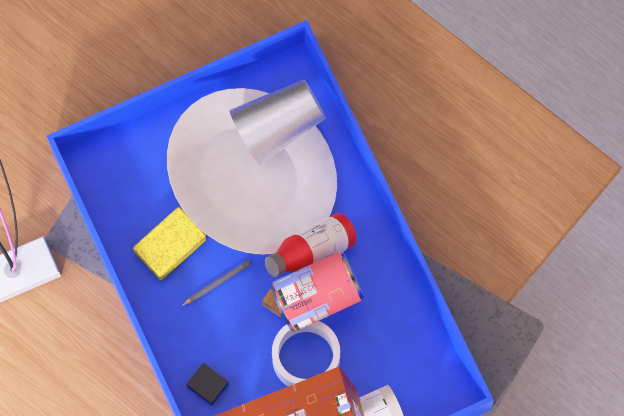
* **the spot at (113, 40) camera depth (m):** 4.06
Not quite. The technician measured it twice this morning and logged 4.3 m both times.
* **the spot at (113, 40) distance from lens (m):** 4.3
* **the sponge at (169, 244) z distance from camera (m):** 4.18
